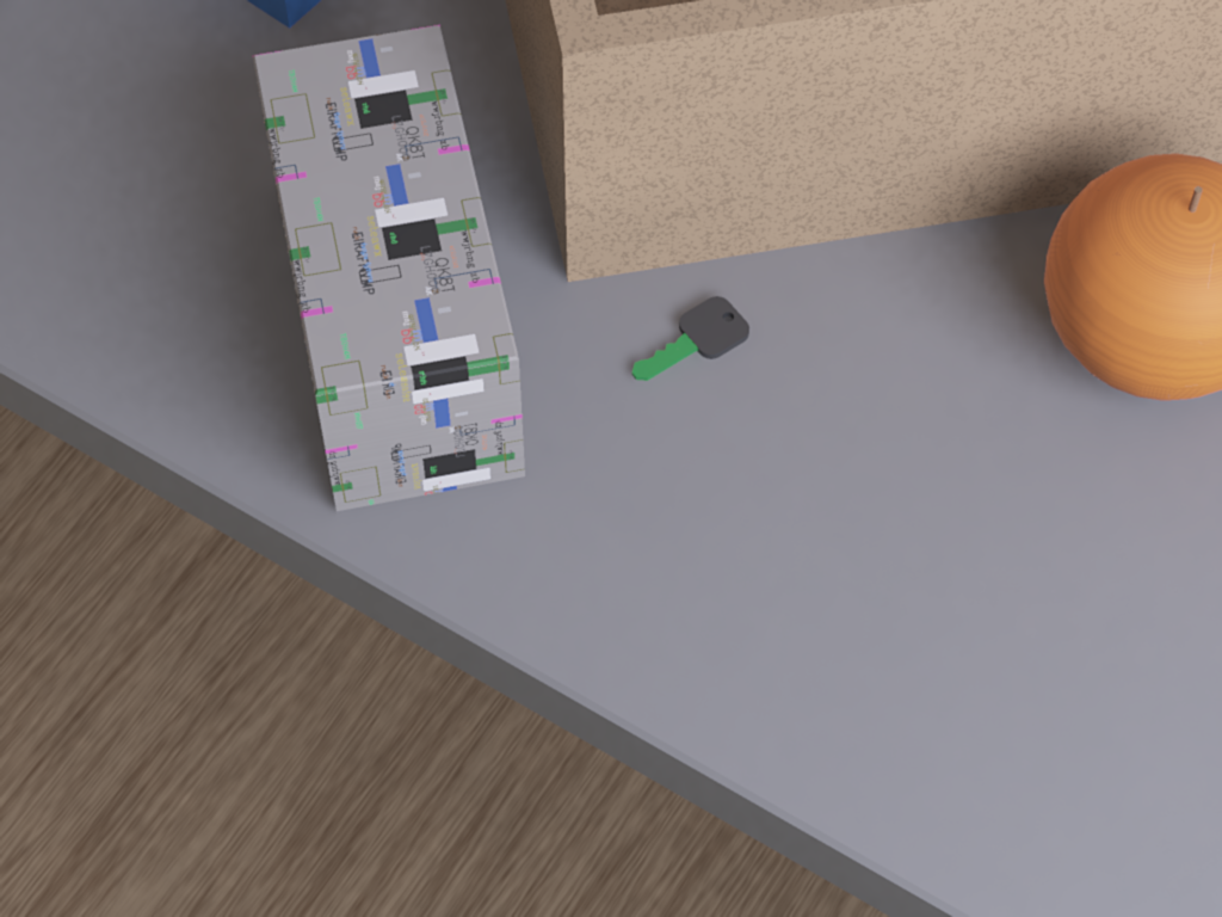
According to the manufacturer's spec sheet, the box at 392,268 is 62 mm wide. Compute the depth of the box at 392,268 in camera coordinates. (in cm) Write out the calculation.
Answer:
Real size = 6.2 cm (from the question)
Edges: (295, 283), (491, 246)
Size in pixels = √((491 - 295)² + (283 - 246)²) = 199 px
Focal length ≈ 2560 px
Depth = focal length · real size / size in pixels = 2560 · 6.2 / 199 = 79.8 cm
